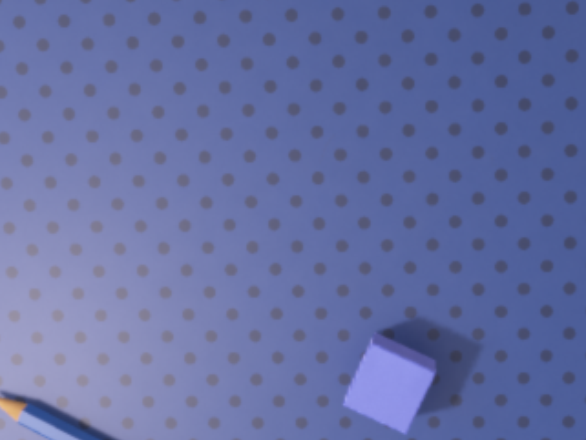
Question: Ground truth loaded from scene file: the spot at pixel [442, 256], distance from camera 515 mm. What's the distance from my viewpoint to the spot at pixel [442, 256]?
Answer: 515 mm

